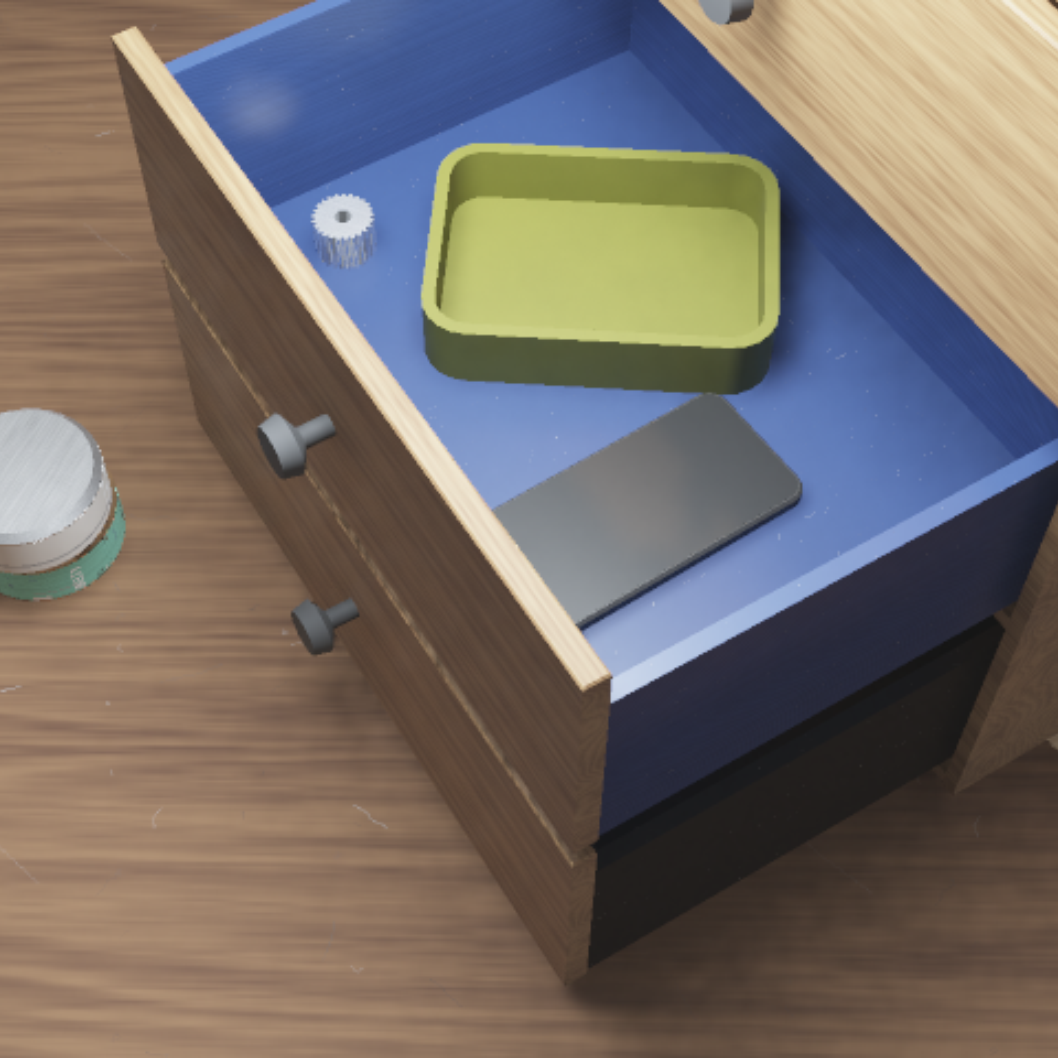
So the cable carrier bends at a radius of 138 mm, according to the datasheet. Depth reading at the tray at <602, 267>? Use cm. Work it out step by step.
True size ≈ 16.1 cm
Edge pixels: (425, 260), (777, 276)
Apparent size = √((777 - 425)² + (276 - 260)²) = 352 px
Focal length ≈ 1920 px
Depth = focal length × true size / apparent size = 1920 × 16.1 / 352 = 87.8 cm
